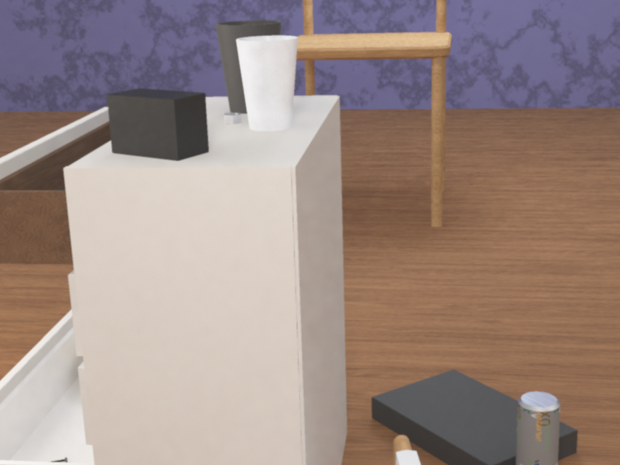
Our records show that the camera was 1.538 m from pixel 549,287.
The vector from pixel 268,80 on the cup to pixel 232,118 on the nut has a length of 0.068 m.
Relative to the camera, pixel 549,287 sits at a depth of 1.538 m.
